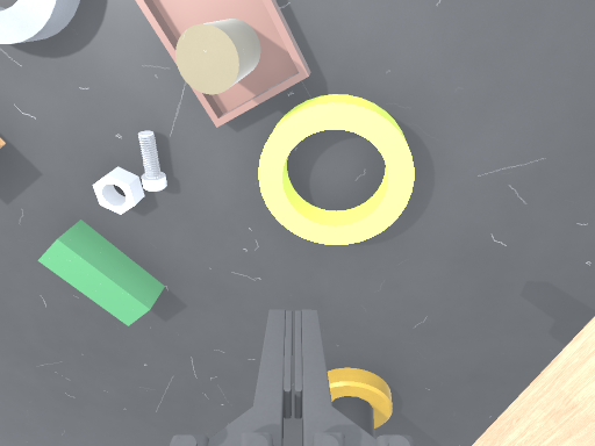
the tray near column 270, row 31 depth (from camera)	24.3 centimeters
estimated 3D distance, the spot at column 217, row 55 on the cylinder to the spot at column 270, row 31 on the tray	6 centimeters
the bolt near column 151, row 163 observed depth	29.2 centimeters
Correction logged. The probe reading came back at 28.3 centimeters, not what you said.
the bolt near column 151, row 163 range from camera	28.3 centimeters
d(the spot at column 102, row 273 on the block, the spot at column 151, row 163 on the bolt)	11.3 centimeters
